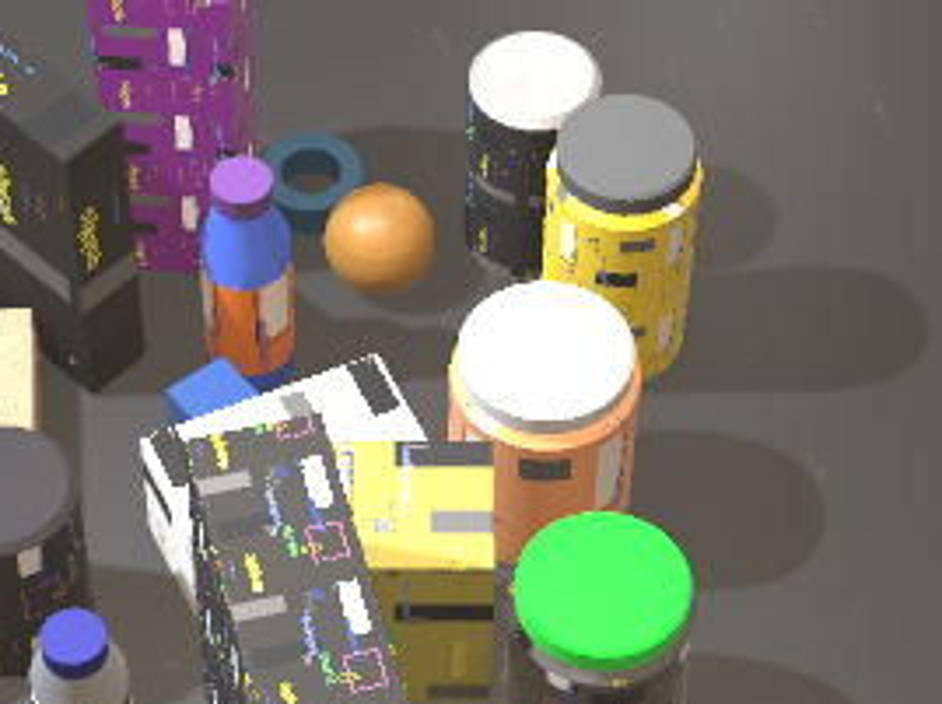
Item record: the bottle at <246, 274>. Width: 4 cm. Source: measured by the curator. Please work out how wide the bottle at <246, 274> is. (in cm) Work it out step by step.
Physical size = 4.0 cm (as stated)
Answer: 4.0 cm
